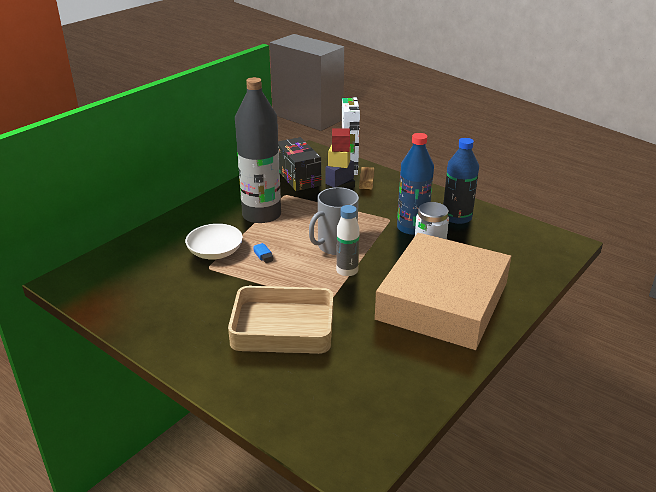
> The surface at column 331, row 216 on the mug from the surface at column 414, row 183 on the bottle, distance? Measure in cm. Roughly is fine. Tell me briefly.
I'd say 19 cm.
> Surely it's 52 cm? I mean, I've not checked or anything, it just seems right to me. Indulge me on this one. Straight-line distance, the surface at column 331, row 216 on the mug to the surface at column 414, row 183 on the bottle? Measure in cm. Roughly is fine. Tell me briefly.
It comes to 19 cm.
